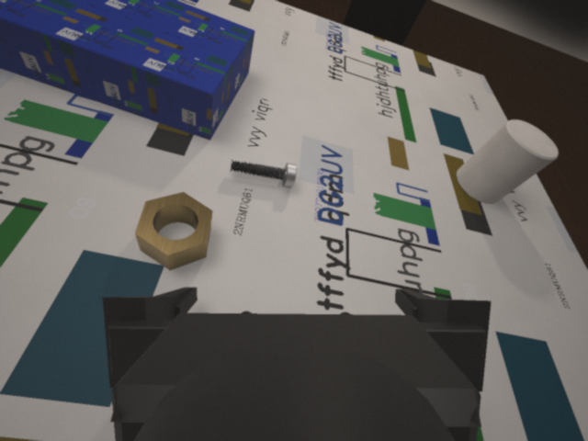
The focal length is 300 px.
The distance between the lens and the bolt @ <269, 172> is 22.5 cm.
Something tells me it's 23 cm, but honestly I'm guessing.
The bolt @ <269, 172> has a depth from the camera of 22.5 cm.
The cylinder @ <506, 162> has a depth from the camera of 26 cm.
